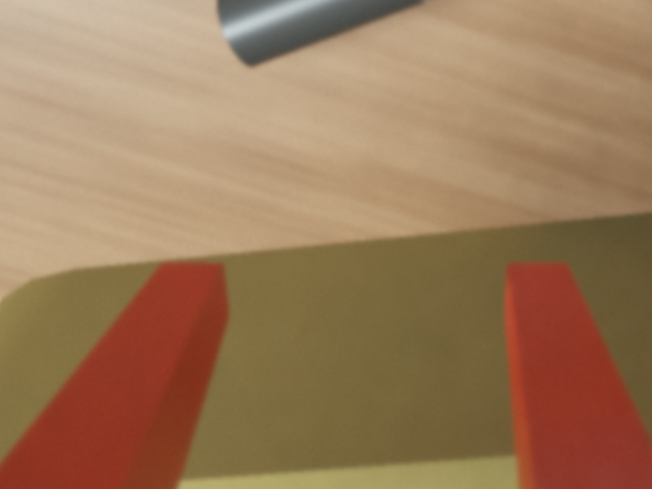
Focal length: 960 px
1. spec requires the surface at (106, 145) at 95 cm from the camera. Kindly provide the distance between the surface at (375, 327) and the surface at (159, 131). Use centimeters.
6
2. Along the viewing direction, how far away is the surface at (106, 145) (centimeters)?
19
